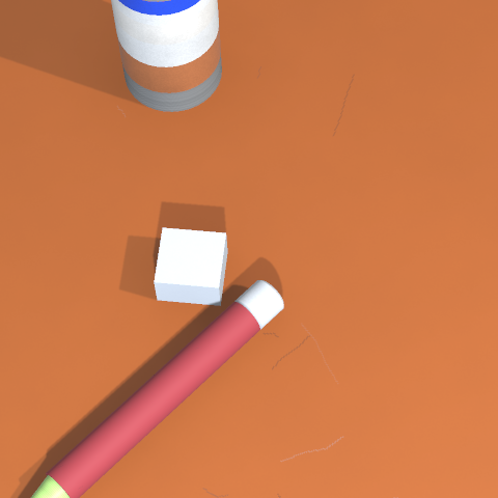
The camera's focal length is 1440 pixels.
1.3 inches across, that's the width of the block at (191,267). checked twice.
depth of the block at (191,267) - 27.2 inches.
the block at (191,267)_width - 1.3 inches.
